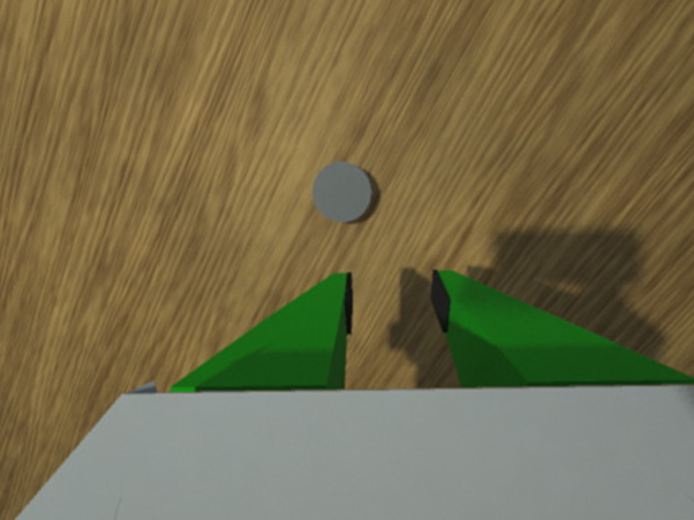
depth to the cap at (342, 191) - 18.8 centimetres
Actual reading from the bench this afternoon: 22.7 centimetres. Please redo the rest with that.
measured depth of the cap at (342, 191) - 22.7 centimetres
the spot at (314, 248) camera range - 26 centimetres
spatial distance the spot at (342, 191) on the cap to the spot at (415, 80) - 9.4 centimetres
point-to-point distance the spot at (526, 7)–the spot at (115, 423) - 28.7 centimetres
